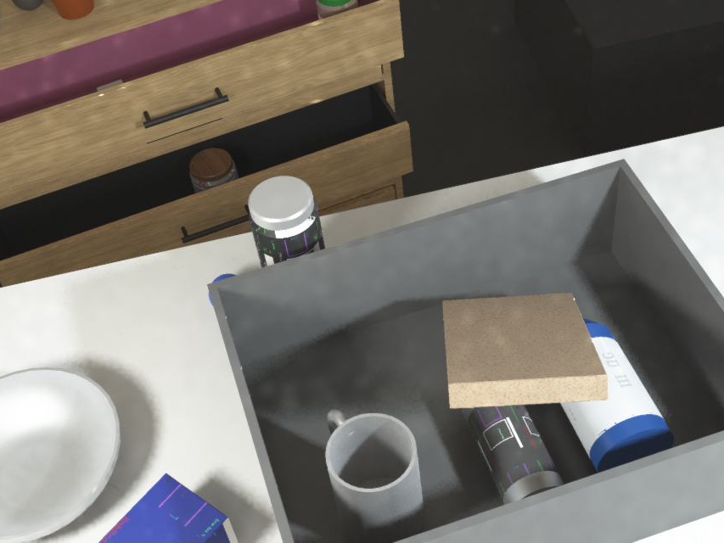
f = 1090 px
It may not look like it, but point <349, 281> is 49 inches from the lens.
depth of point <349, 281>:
49 inches
